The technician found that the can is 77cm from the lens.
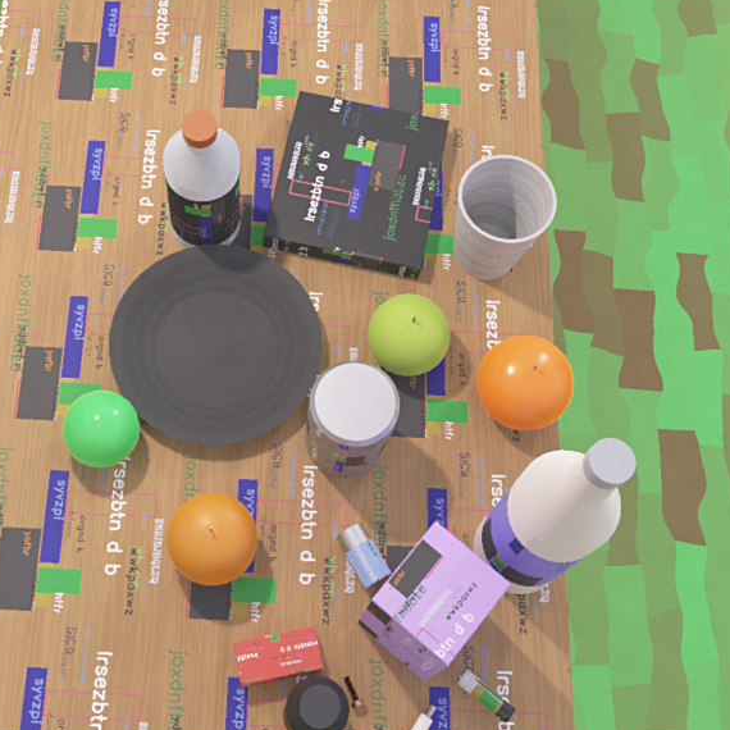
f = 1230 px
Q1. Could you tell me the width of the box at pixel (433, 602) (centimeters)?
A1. 5.5cm

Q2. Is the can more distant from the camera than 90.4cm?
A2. no

